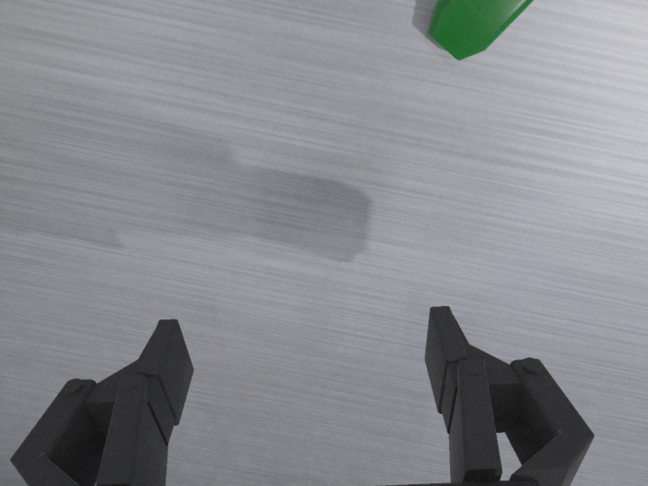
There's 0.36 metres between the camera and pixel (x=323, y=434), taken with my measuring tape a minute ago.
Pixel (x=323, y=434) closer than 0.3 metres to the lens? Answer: no
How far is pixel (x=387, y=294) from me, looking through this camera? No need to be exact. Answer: 0.25 metres
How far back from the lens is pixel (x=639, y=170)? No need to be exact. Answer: 0.19 metres
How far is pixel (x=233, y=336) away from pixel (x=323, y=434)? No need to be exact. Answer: 0.13 metres
